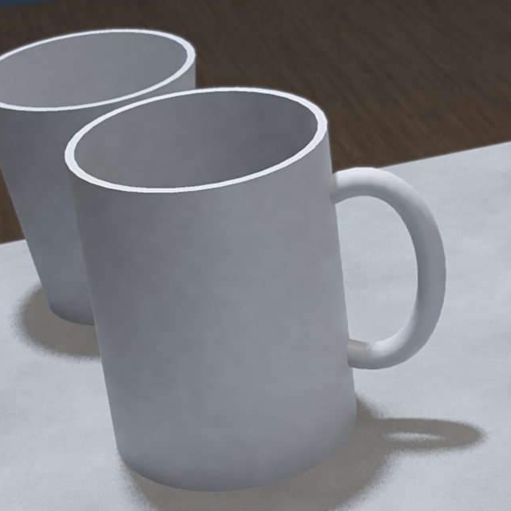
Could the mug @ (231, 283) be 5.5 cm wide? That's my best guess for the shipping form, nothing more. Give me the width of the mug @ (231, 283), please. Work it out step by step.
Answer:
Distance from the camera ≈ 58.6 cm
Edge pixels: (93, 312), (443, 249)
Size in the image = √((443 − 93)² + (312 − 249)²) = 356 px
Focal length ≈ 1700 px
Physical size = distance from the camera × size in the image ÷ focal length = 58.6 × 356 ÷ 1700 = 12.3 cm
